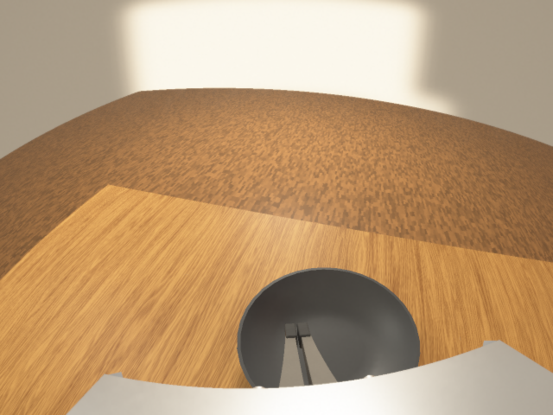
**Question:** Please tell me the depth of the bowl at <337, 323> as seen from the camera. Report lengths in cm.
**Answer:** 25.7 cm

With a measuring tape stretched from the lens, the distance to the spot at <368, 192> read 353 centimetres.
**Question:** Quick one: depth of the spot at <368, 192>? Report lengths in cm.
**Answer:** 353 cm

